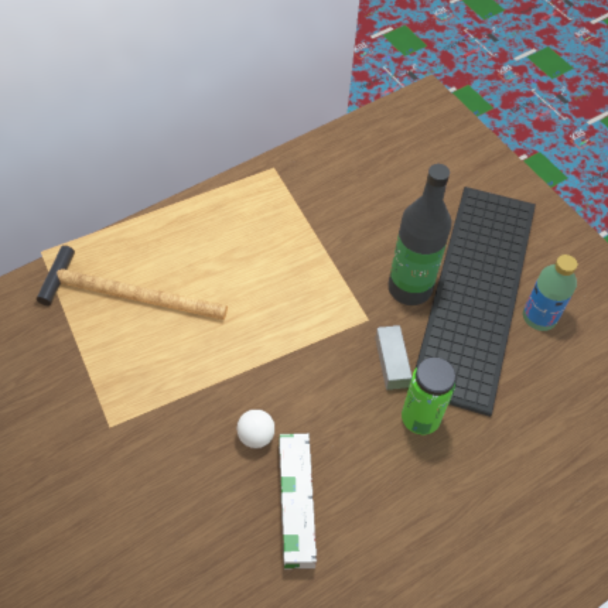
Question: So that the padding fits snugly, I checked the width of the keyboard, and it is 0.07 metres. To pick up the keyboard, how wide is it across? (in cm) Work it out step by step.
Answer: Physical size: about 7.0 cm, as given
There's nothing to calculate: the width is 7.0 cm.
